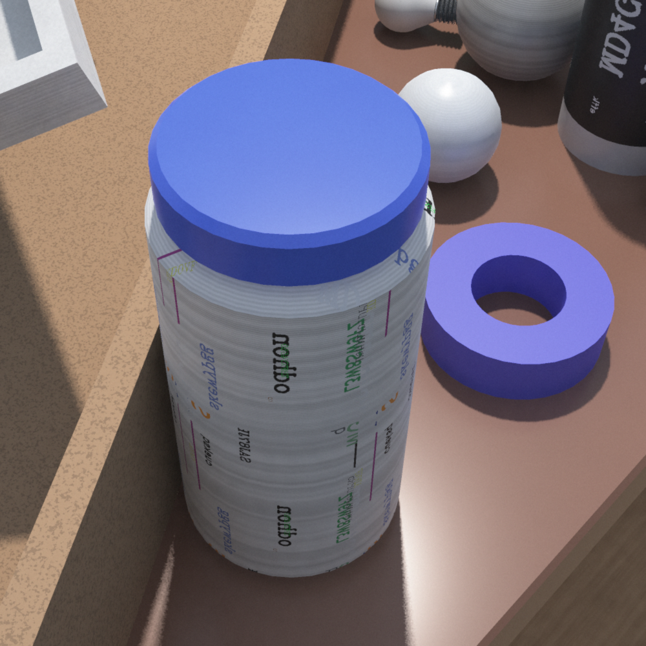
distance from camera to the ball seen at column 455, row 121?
40.3 cm
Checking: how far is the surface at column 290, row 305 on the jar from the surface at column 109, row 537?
8.6 cm
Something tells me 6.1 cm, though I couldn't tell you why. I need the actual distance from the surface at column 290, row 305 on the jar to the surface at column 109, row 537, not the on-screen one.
8.6 cm
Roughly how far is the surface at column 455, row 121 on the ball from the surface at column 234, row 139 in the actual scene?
18.2 cm
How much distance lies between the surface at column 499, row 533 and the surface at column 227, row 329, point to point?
13.7 cm
